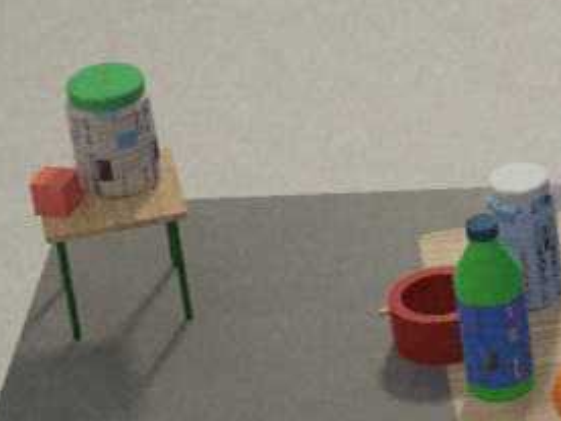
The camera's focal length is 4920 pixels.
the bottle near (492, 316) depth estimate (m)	4.53
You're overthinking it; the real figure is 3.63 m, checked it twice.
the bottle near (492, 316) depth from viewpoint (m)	3.63
